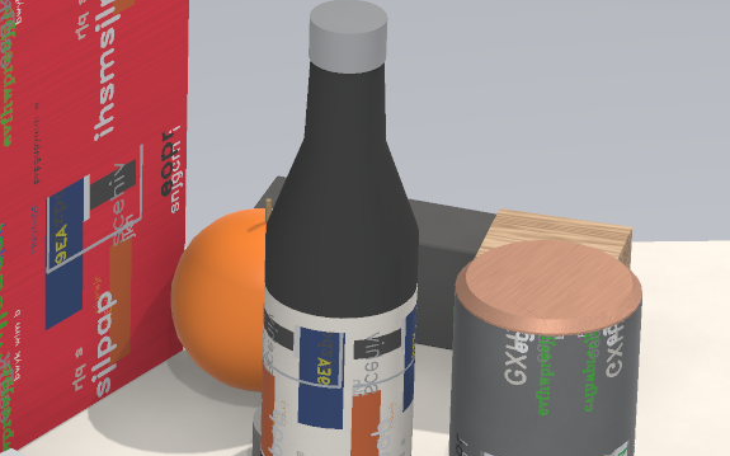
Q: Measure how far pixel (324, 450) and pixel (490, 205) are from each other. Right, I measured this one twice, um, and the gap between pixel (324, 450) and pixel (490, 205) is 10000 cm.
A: Roughly 230 cm. The 10000 cm figure must have the wrong number or unit.
